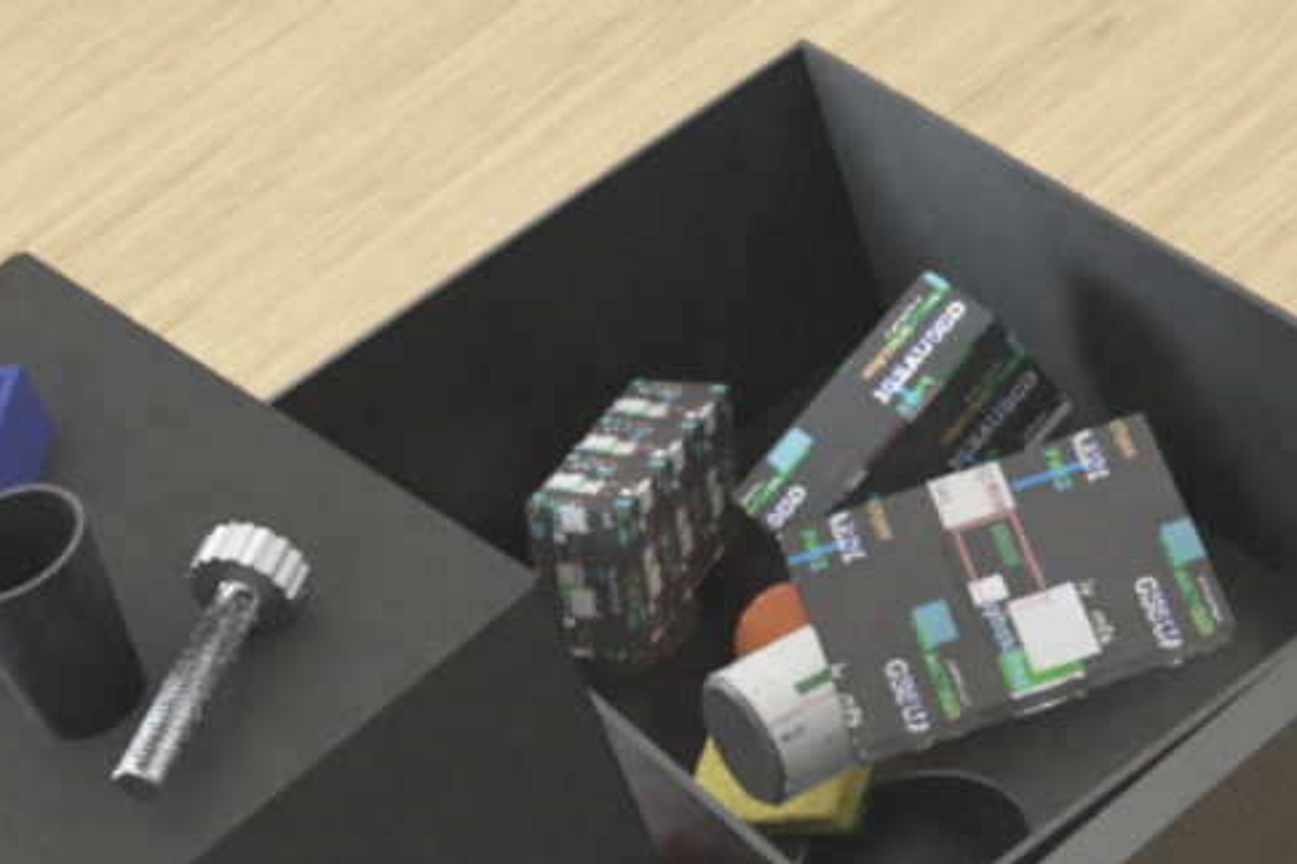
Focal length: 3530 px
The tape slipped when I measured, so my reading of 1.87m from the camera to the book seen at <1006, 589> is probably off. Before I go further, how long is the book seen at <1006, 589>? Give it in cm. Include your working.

Depth ≈ 175.8 cm
Endpoints: (821, 651), (1192, 527)
Apparent size = √((1192 - 821)² + (651 - 527)²) = 391 px
Actual size = depth · apparent size / focal length = 175.8 · 391 / 3530 = 19.5 cm
